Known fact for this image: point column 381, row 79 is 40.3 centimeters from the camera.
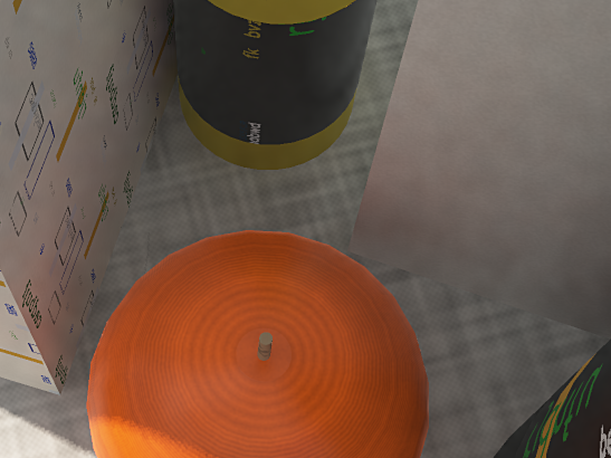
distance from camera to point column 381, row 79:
40.3 centimeters.
